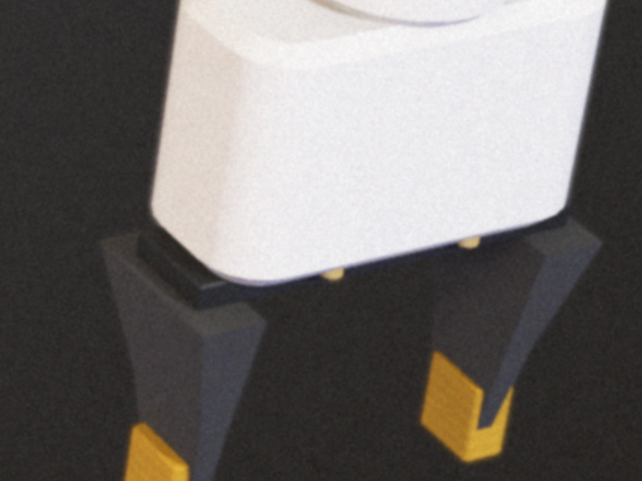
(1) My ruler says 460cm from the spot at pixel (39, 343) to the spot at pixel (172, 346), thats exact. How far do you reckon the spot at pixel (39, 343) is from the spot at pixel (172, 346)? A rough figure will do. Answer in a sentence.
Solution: It comes to 460cm.
